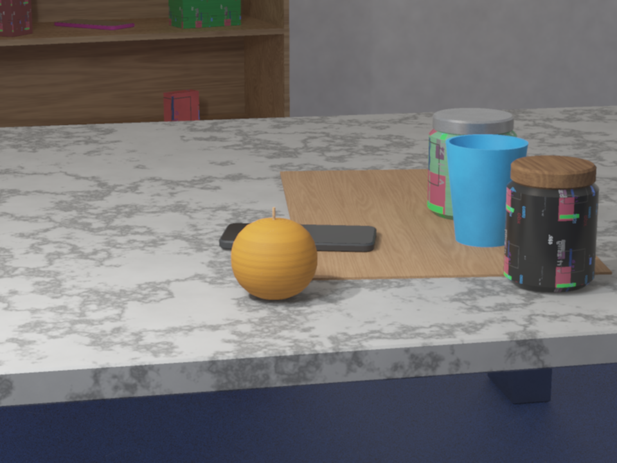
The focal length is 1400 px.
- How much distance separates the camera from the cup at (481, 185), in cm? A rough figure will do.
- 127 cm
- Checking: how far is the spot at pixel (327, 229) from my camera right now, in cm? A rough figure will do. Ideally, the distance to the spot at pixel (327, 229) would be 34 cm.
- 133 cm
